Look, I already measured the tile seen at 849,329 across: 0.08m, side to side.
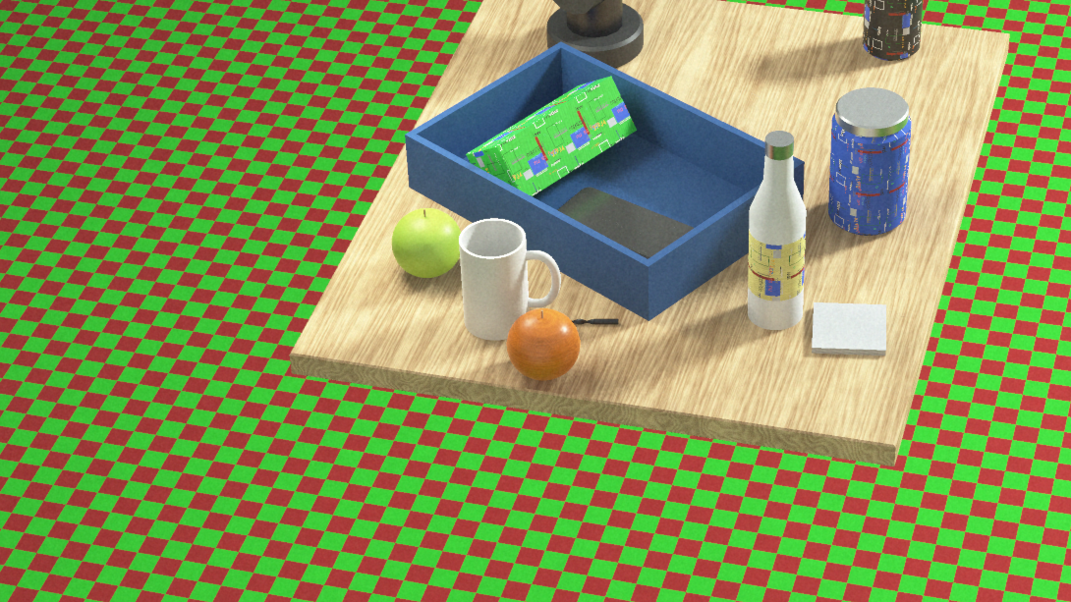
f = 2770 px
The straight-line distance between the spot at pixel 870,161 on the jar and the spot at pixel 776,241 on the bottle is 0.2m.
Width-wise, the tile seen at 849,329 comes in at 0.08m.
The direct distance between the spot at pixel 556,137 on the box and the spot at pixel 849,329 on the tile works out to 0.44m.
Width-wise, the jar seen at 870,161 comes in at 0.09m.
